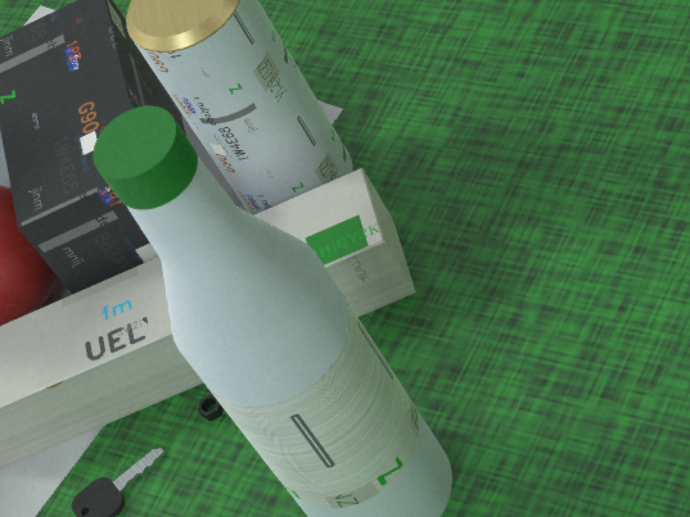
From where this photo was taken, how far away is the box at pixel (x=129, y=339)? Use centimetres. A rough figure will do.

I'd estimate 91 centimeters.

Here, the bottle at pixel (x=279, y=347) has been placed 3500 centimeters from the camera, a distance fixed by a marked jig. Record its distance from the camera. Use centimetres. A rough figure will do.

3500 centimeters can't be right. It looks like about 74 centimeters.

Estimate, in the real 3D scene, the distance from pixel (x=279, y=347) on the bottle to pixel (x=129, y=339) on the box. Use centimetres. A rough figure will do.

Roughly 18 centimeters in a straight line.

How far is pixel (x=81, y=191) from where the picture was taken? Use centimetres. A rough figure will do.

The camera is 92 centimeters from pixel (x=81, y=191).

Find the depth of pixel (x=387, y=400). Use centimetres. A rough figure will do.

The camera is 80 centimeters from pixel (x=387, y=400).

